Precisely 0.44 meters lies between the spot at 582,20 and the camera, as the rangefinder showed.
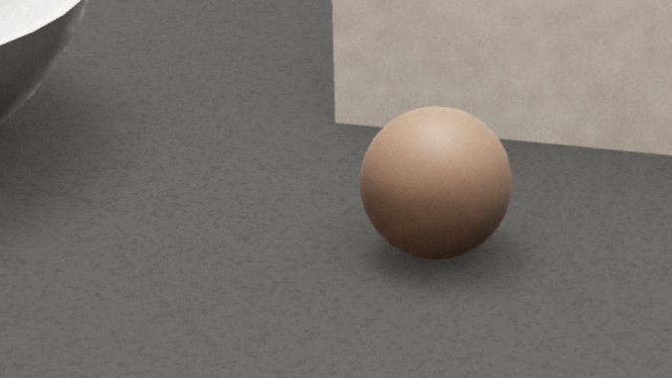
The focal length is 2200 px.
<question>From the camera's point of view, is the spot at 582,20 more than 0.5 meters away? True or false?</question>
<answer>false</answer>
